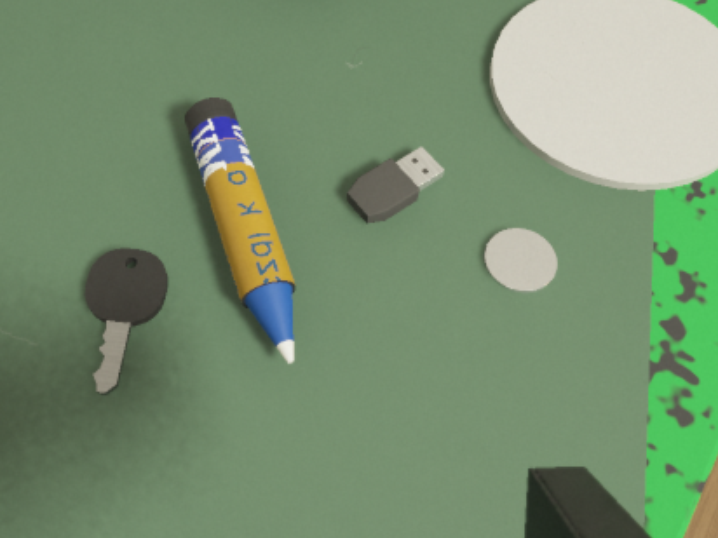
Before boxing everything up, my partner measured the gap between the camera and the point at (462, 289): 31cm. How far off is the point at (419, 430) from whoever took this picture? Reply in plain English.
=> 28.6cm from the camera.
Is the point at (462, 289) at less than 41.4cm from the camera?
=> yes
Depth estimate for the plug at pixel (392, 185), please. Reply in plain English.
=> 31.8cm from the camera.
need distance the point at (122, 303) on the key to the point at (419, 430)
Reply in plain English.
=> It comes to 11.2cm.
